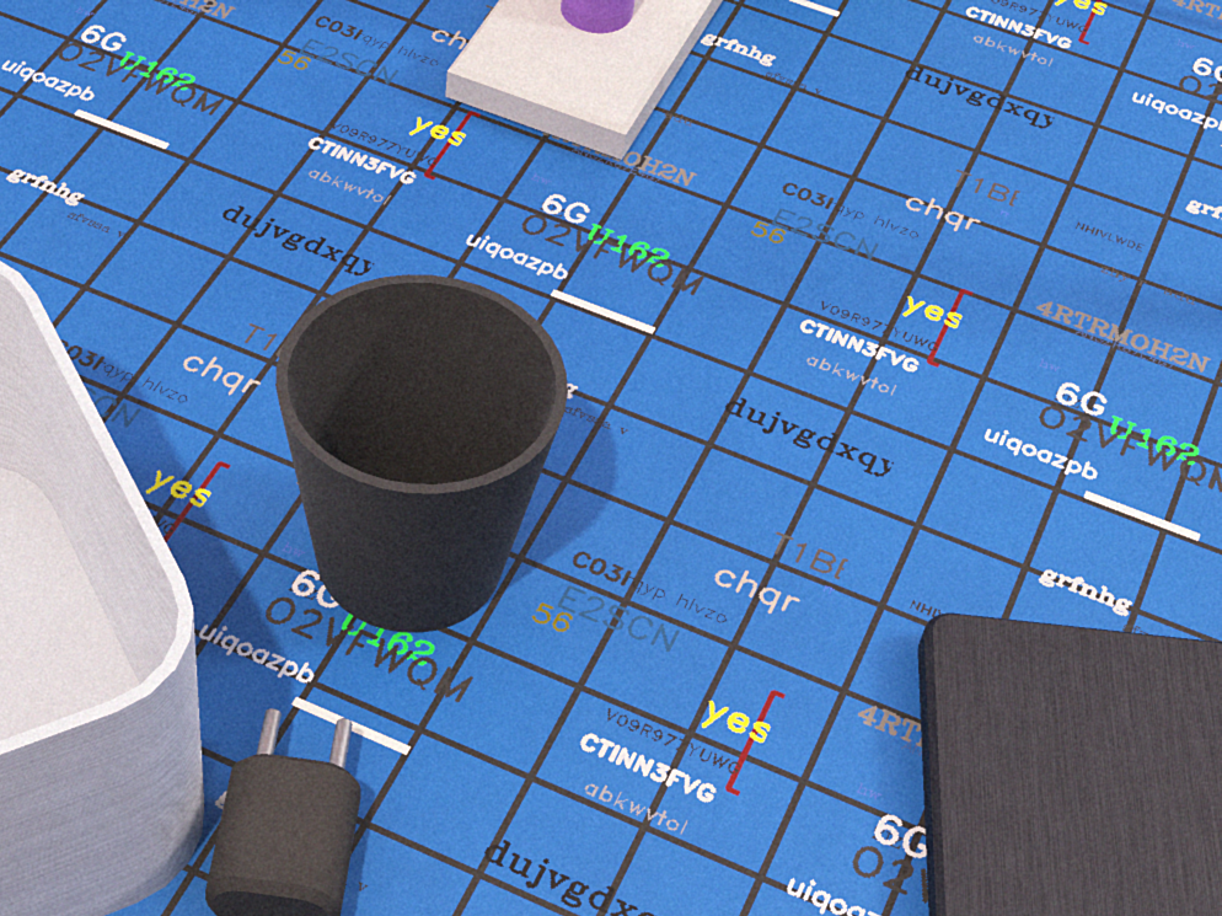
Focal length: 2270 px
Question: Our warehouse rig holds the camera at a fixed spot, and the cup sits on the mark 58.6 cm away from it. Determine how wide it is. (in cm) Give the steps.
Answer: Depth ≈ 58.6 cm (from the question)
Endpoints: (298, 480), (562, 417)
Span in pixels = √((562 - 298)² + (480 - 417)²) = 271 px
Actual span = depth · span in pixels / focal length = 58.6 · 271 / 2270 = 7.0 cm
